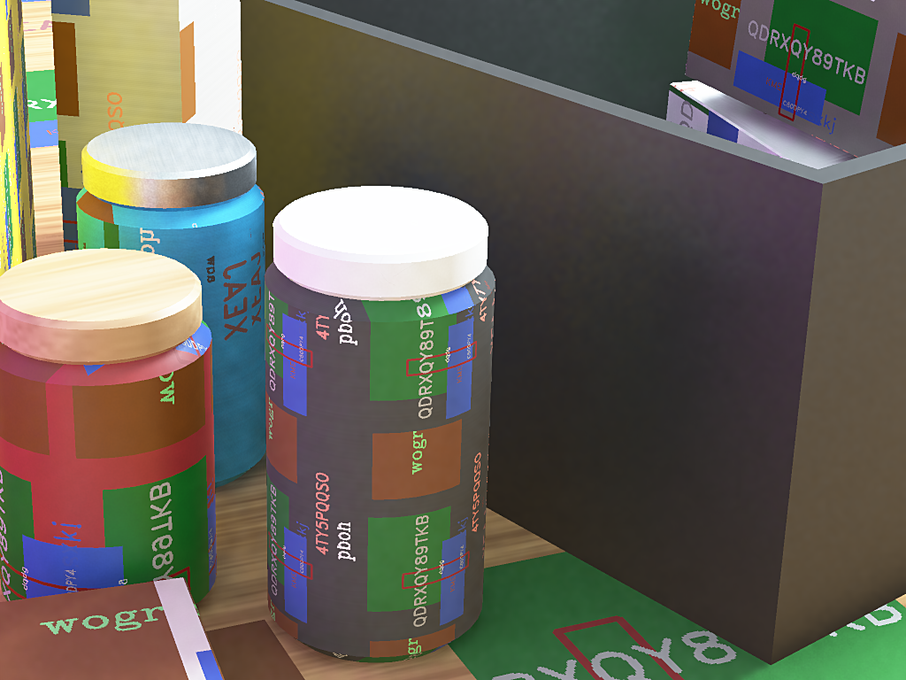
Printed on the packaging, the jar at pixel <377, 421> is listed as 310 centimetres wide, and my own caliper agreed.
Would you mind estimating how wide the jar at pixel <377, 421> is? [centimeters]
310 centimetres can't be right. It looks like about 7.2 centimetres.
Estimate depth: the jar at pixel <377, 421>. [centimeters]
about 60.9 centimetres
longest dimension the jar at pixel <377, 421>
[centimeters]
about 15.7 centimetres
